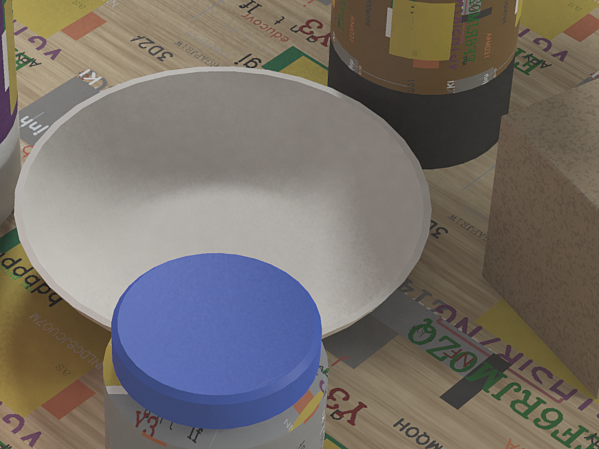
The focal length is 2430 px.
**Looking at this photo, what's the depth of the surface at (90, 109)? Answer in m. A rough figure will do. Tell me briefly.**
That's 0.96 m.

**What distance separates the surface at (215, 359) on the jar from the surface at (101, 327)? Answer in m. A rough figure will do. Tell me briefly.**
I'd say 0.19 m.

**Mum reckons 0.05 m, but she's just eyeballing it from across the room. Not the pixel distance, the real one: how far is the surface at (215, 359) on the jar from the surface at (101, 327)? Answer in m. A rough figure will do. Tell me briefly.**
My estimate is 0.19 m.

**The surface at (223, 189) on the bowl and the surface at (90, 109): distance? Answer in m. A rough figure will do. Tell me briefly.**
The distance is about 0.06 m.

